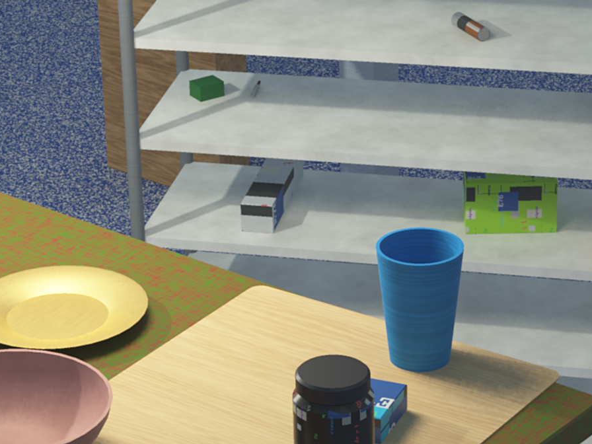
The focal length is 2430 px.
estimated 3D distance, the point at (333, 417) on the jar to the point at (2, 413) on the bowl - 0.34 metres.
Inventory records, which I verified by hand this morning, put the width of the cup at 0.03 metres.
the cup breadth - 0.03 metres.
